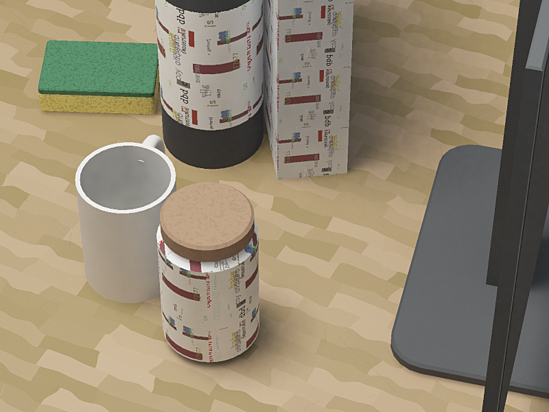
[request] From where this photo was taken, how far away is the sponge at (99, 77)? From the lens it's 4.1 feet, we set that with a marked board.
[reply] The range from the camera to the sponge at (99, 77) is 4.1 feet.
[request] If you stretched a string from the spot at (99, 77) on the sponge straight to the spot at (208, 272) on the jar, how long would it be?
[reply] Measured in 3D, the distance from the spot at (99, 77) on the sponge to the spot at (208, 272) on the jar is 0.8 feet.
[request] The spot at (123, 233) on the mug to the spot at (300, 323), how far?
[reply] A string stretched from the spot at (123, 233) on the mug to the spot at (300, 323) would measure 0.4 feet.
